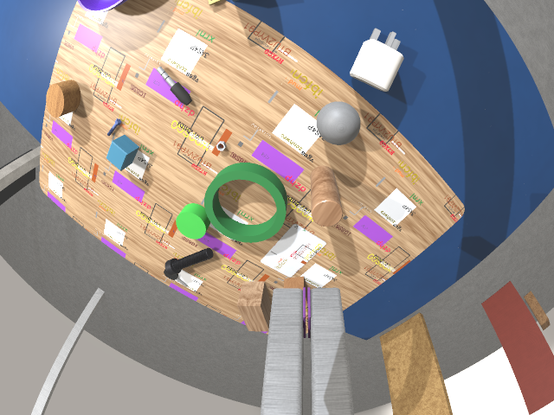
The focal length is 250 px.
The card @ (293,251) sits 340 mm from the camera.
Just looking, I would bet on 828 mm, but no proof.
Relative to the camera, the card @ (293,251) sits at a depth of 340 mm.
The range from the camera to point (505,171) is 239 mm.
